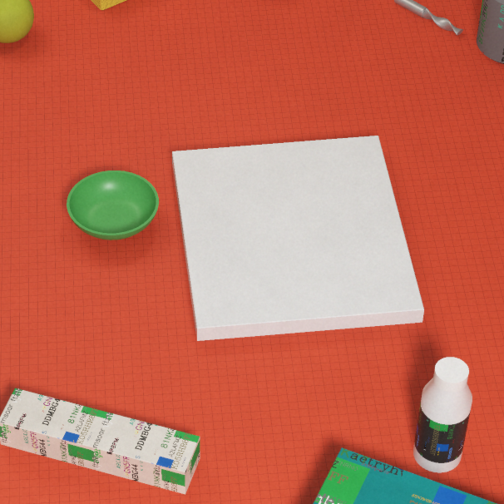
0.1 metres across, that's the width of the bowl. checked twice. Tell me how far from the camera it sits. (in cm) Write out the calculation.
True size ≈ 10.0 cm (as stated)
Edge pixels: (66, 205), (158, 205)
Apparent size = 158 - 66 = 92 px
Focal length ≈ 1650 px
Distance = focal length * true size / apparent size = 1650 * 10.0 / 92 = 179.3 cm
